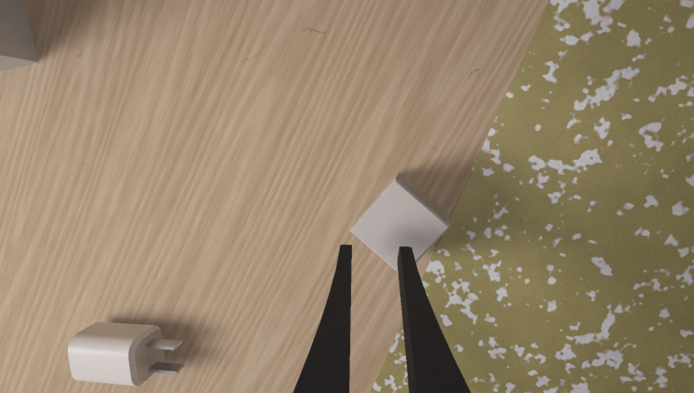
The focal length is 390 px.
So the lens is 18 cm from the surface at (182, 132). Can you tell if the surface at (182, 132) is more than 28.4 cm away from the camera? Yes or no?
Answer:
No.
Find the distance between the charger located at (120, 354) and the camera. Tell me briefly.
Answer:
That's 17.9 cm.
